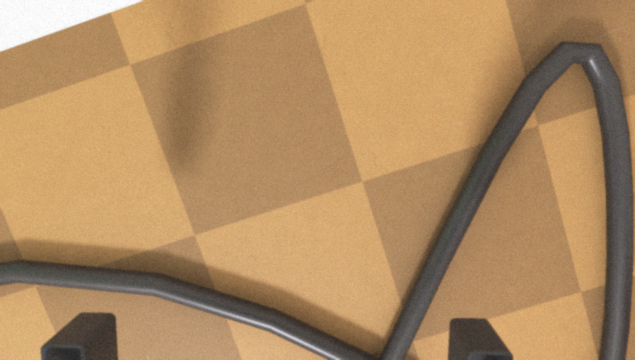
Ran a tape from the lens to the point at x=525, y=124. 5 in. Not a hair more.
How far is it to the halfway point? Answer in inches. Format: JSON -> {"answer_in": 2.5}
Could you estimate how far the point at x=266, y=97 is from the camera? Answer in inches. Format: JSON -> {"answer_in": 5}
